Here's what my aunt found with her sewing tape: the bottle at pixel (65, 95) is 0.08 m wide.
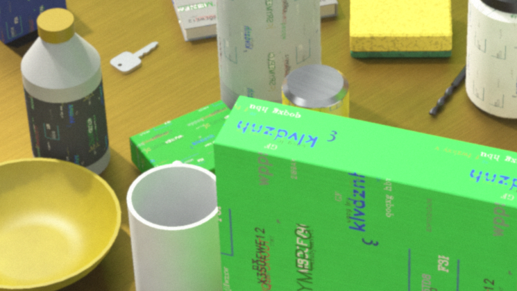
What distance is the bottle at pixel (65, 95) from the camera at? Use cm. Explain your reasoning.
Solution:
Physical span: about 8.0 cm, as given
Edges: (24, 97), (102, 88)
Span in the image = sqrt((102 - 24)^2 + (97 - 88)^2) = 79 px
Focal length: about 2290 px
Depth = focal length * physical span / span in the image = 2290 * 8.0 / 79 = 231.9 cm
